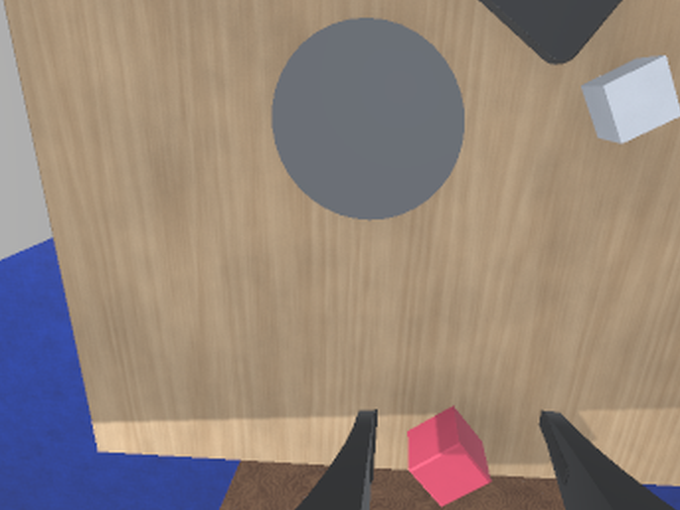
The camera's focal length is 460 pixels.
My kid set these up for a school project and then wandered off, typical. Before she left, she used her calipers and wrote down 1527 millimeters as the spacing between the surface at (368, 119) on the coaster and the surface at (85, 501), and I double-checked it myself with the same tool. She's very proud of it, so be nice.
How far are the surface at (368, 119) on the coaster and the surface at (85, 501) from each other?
1527 millimeters.
